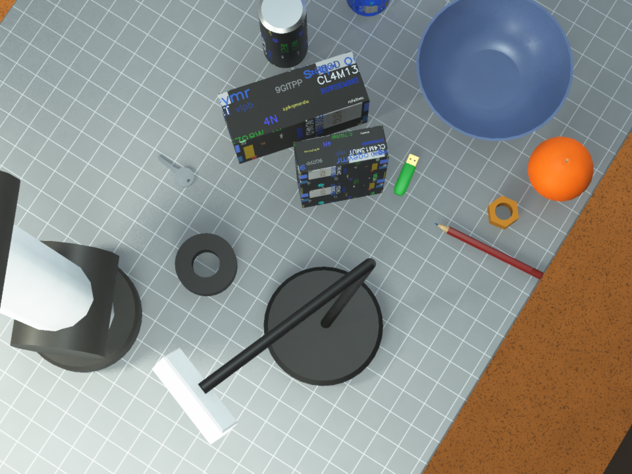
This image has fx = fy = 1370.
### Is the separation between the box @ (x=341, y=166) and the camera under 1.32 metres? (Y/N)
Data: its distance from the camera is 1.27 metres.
Y

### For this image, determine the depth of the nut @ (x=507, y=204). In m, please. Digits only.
1.41

